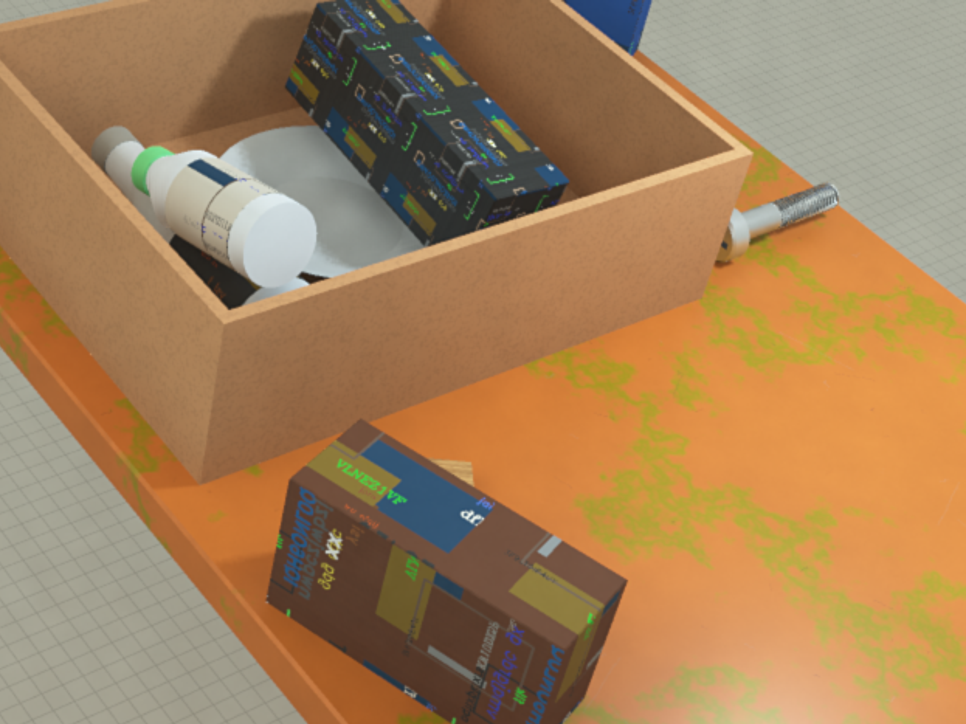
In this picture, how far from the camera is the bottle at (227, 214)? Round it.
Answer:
109 cm
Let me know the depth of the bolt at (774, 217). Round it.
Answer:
135 cm
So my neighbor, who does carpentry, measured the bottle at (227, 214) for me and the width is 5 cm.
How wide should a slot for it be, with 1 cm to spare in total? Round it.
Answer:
6 cm
